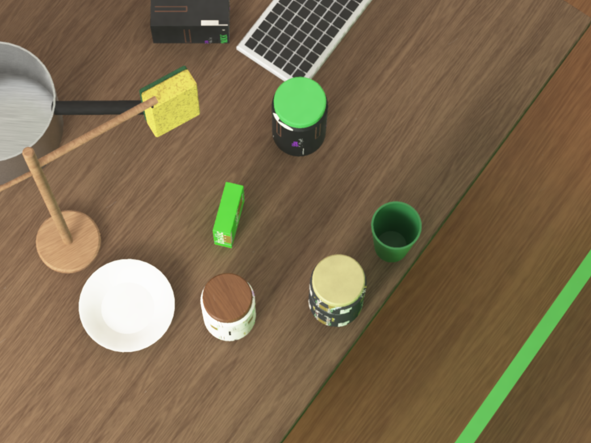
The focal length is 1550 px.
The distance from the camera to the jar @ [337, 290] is 2.3m.
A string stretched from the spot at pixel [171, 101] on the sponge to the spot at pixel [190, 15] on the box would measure 0.4m.
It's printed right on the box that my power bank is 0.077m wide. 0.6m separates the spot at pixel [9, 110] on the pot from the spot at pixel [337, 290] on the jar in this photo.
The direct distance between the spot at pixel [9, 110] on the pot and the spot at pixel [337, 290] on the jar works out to 0.6m.
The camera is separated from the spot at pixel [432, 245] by 2.9m.
